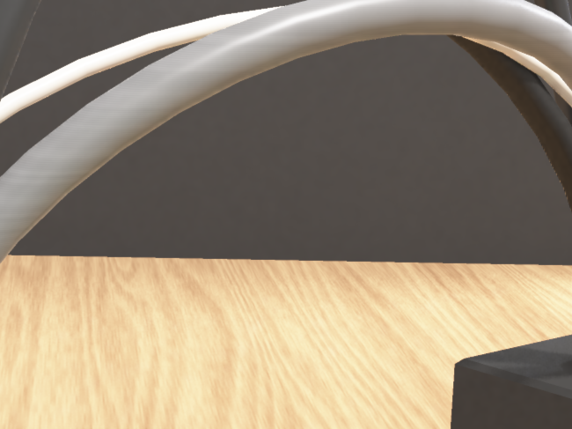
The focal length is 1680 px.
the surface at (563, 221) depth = 92.8 cm
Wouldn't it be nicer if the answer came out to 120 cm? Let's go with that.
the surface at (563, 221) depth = 92.8 cm
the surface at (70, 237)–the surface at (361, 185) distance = 15.9 cm
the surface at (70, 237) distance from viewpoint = 89.5 cm
